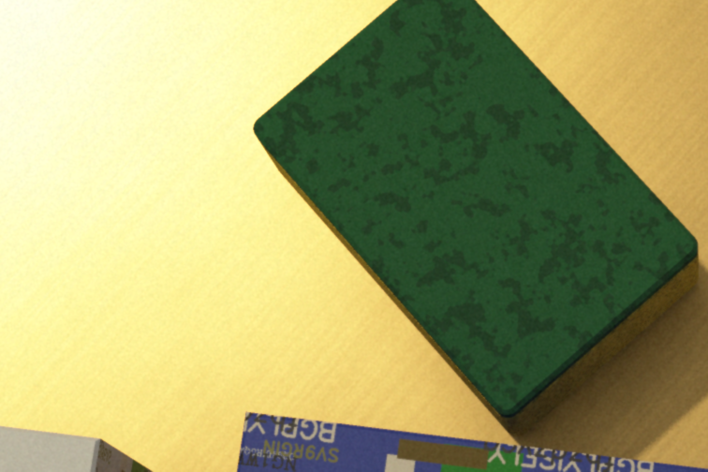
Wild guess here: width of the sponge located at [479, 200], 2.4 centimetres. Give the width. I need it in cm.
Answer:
5.9 centimetres wide.
